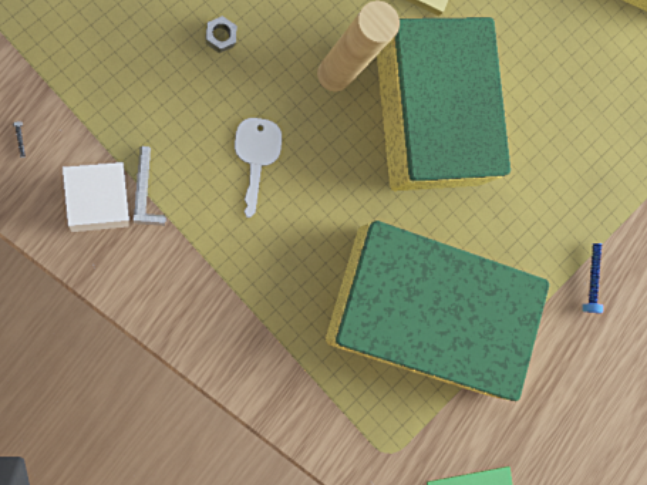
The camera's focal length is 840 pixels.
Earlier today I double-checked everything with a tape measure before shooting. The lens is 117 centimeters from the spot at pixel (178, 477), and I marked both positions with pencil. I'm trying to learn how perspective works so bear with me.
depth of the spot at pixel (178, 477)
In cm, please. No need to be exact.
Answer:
117
